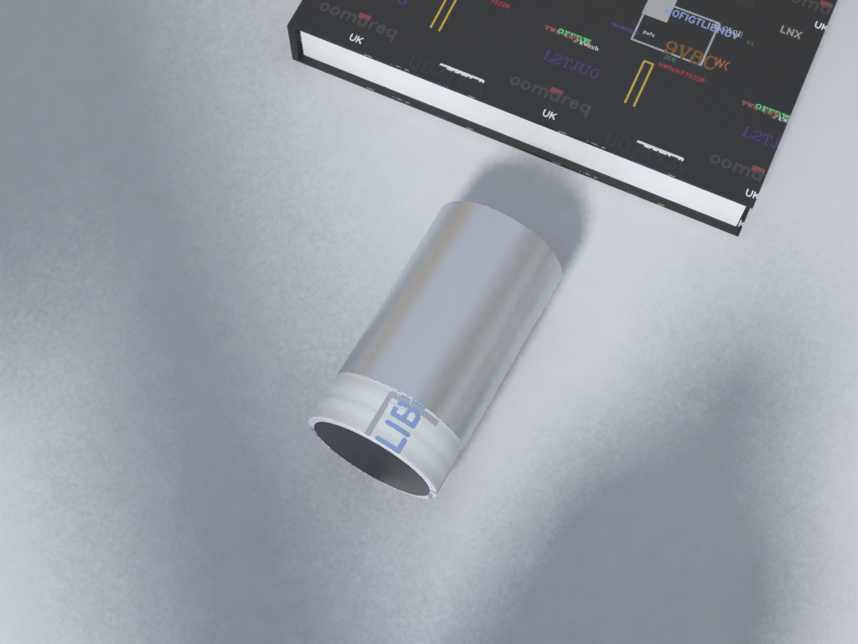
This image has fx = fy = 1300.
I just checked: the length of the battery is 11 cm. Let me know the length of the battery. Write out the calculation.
Actual size = 11.0 cm (your figure)
There's nothing to calculate: the length is 11.0 cm.
